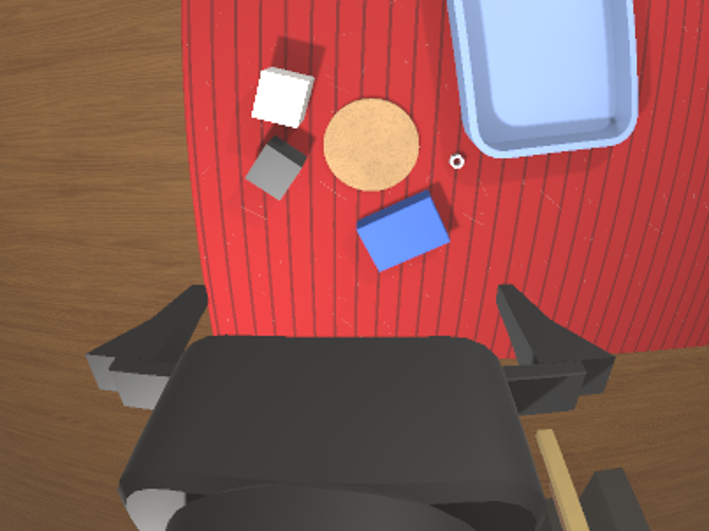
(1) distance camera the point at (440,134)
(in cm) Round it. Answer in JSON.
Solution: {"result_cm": 43}
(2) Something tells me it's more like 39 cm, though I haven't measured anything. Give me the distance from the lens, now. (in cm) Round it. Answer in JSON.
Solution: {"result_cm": 43}
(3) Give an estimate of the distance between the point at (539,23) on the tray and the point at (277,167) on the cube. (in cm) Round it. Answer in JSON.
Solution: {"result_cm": 29}
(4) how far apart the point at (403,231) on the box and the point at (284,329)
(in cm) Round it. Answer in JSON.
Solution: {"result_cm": 20}
